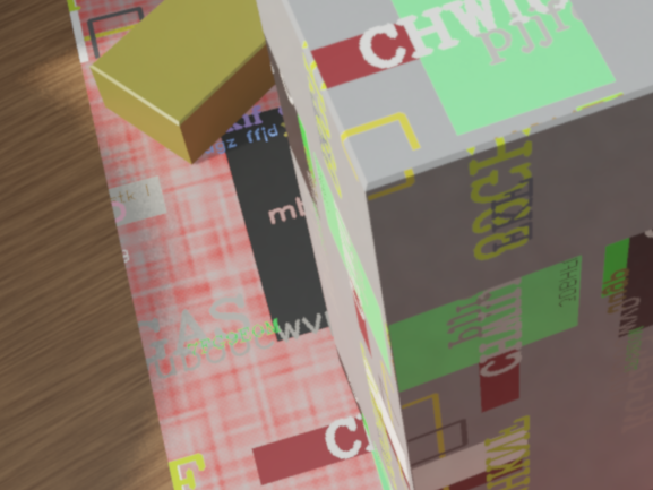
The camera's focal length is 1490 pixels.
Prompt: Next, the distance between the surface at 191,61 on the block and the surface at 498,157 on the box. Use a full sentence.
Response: The straight-line distance between the surface at 191,61 on the block and the surface at 498,157 on the box is 0.245 metres.

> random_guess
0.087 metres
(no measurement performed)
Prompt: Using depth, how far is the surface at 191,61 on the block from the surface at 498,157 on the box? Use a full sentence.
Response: The Euclidean distance from the surface at 191,61 on the block to the surface at 498,157 on the box measures 0.245 metres.

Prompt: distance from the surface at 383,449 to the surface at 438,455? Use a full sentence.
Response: Measured point to point, the surface at 383,449 and the surface at 438,455 are 0.061 metres apart.

